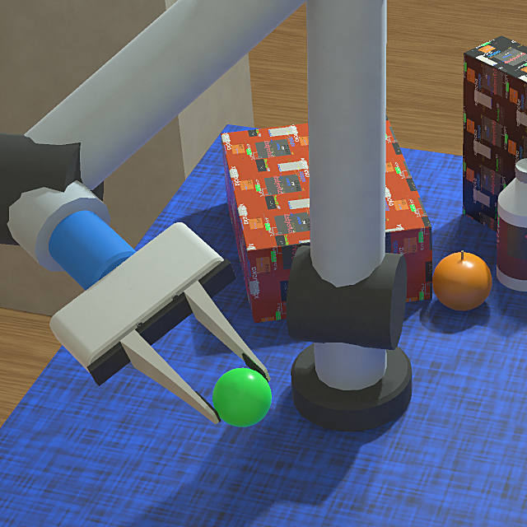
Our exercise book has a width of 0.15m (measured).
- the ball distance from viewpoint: 1.12m
